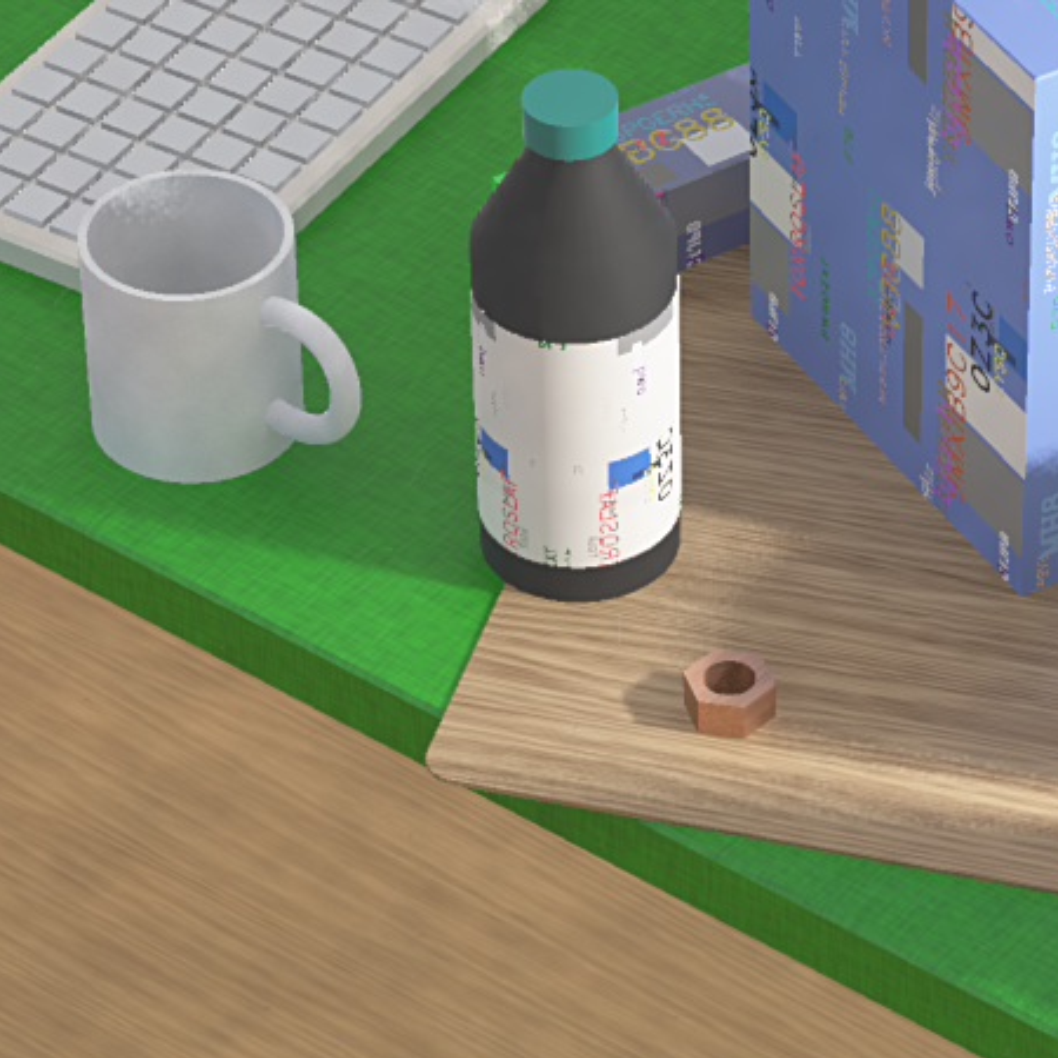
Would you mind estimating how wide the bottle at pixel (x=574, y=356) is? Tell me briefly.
roughly 0.06 metres
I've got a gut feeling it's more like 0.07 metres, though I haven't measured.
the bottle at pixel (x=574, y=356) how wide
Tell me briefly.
It's about 0.06 metres across.
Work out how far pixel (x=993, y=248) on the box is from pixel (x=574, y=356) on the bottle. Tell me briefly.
roughly 0.13 metres
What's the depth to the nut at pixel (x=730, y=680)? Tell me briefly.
It's 2.26 metres away.
